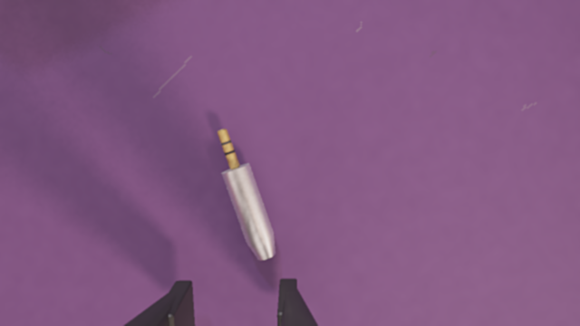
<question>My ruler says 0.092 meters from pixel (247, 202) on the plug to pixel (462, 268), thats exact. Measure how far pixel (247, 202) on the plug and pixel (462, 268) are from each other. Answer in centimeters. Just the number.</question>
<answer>9.2</answer>
